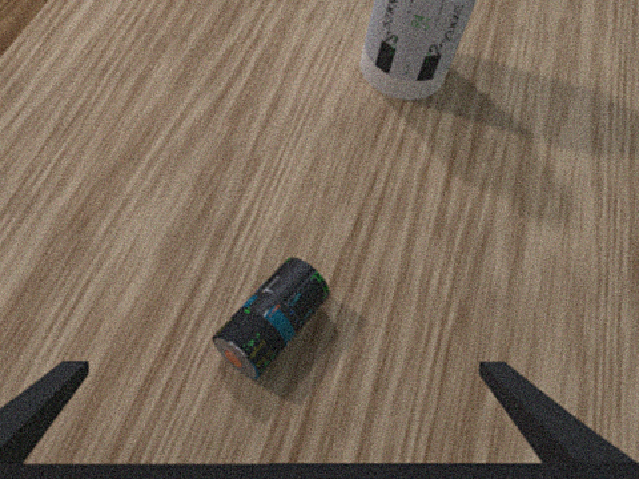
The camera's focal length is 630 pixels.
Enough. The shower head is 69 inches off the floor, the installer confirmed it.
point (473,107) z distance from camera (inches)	15
